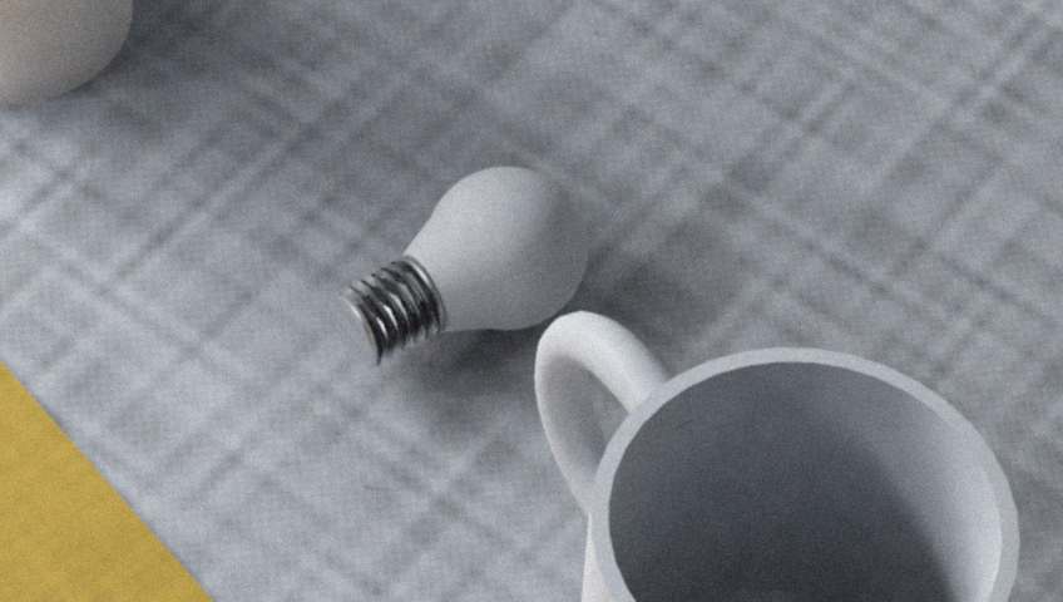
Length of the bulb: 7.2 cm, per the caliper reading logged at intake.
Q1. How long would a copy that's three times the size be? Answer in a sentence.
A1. That comes to 21.6 cm.

